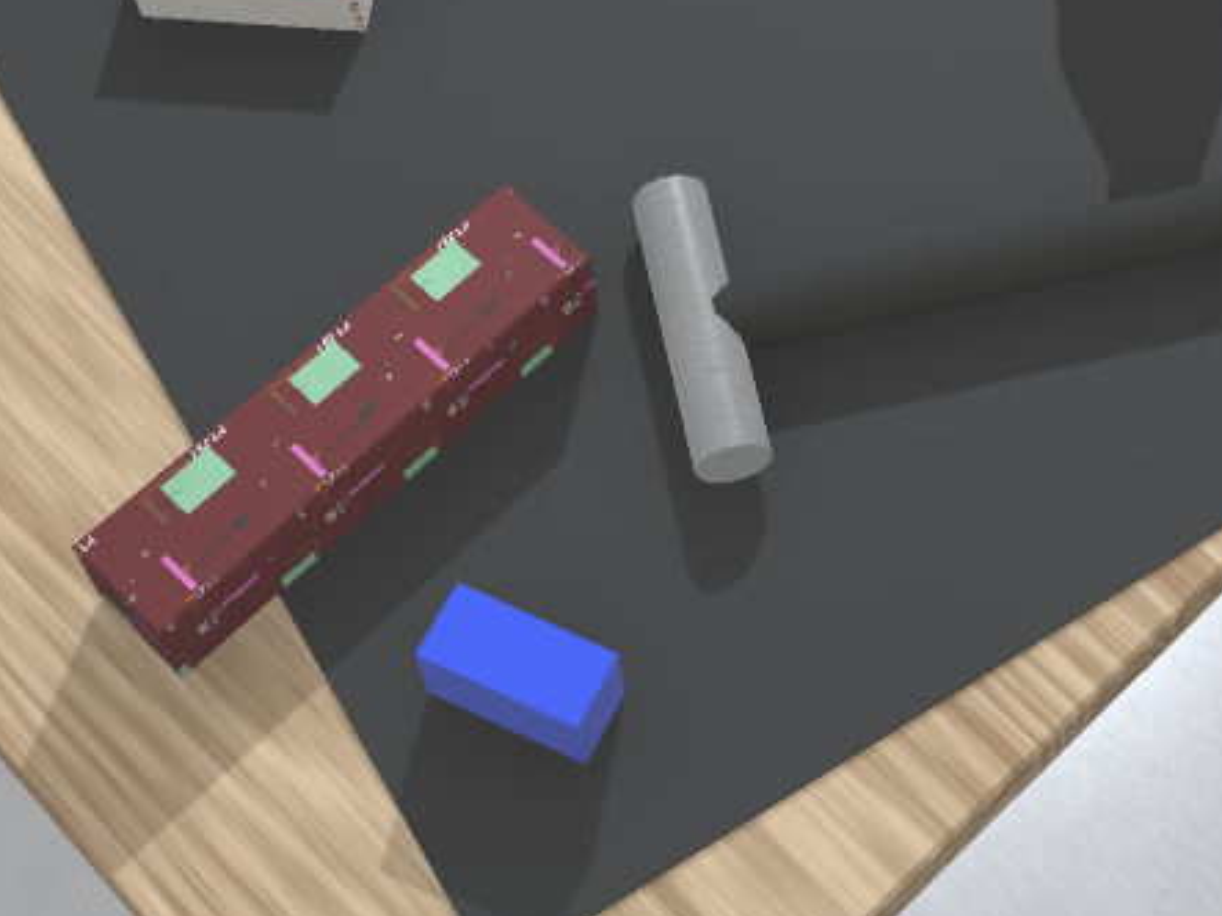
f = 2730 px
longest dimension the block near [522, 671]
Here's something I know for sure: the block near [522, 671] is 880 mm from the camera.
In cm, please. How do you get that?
Distance from the camera ≈ 88.0 cm (as stated)
Edge pixels: (432, 631), (612, 714)
Size in the image = √((612 - 432)² + (714 - 631)²) = 198 px
Actual size = distance from the camera × size in the image / focal length = 88.0 × 198 / 2730 = 6.4 cm
